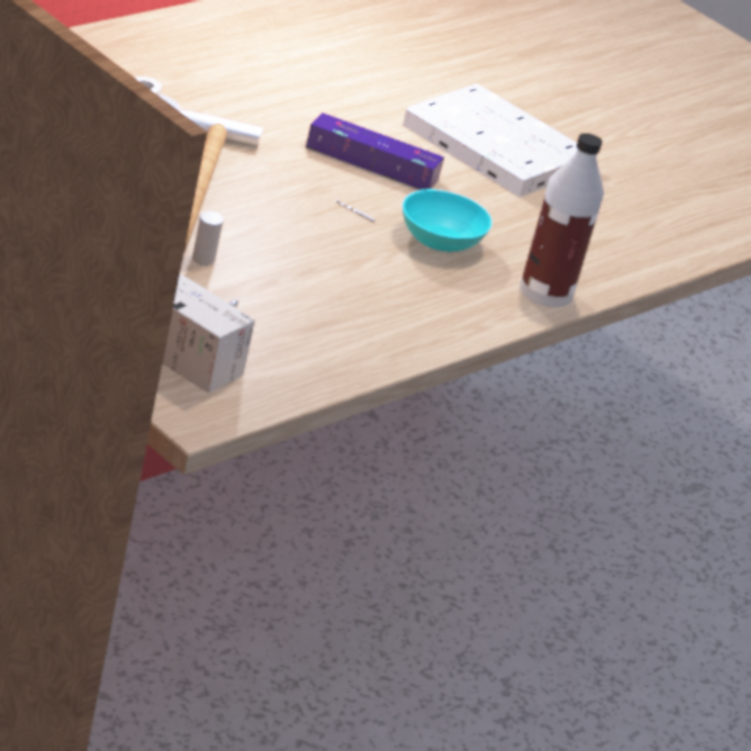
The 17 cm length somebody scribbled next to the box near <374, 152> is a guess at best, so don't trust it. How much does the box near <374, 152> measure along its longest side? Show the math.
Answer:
Depth: about 331.5 cm
Edges: (310, 128), (438, 175)
Span in pixels = sqrt((438 - 310)^2 + (175 - 128)^2) = 136 px
Focal length: about 2540 px
True span = depth * span in pixels / focal length = 331.5 * 136 / 2540 = 17.7 cm
